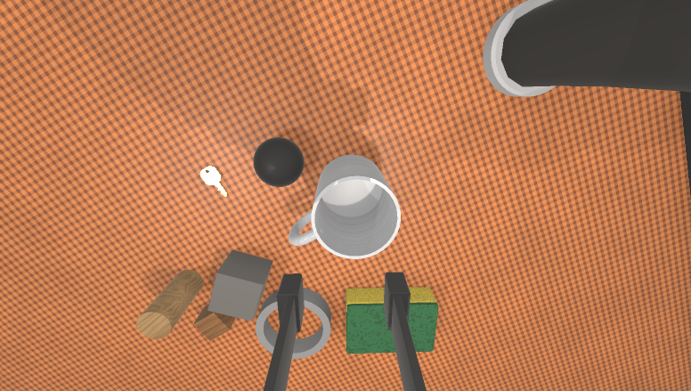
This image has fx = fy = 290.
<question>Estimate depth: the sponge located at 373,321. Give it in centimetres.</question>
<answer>36.3</answer>
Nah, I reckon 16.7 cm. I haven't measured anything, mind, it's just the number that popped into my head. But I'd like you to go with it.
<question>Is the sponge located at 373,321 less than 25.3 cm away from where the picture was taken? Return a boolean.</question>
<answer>False</answer>
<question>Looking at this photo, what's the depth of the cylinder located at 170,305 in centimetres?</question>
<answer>31.8</answer>
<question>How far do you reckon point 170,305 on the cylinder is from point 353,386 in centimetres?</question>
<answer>29.3</answer>
